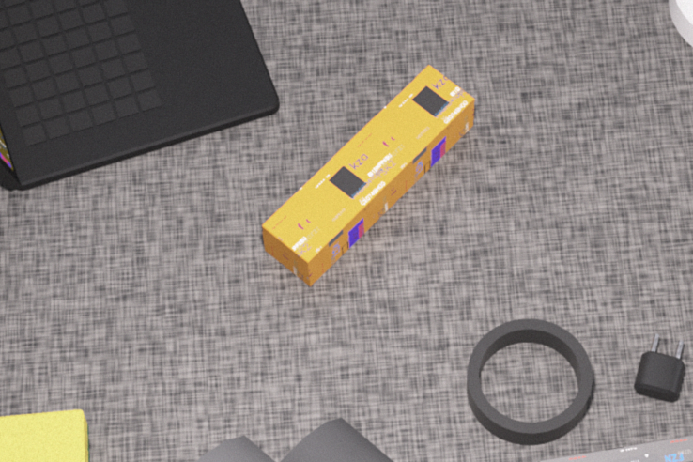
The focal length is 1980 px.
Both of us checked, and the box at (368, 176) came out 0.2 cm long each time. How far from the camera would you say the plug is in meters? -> about 1.48 m
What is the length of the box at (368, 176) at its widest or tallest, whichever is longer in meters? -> I think there's been a mix-up: it looks like 0.2 m, not 0.2 cm.
